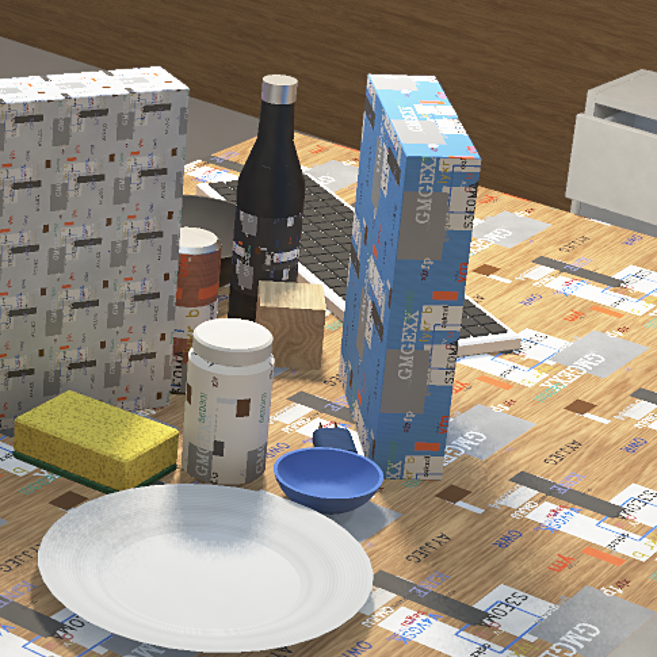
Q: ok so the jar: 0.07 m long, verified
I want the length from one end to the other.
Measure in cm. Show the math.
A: Real size ≈ 7.0 cm (from the question)
No estimate is needed, so the answer is 7.0 cm.
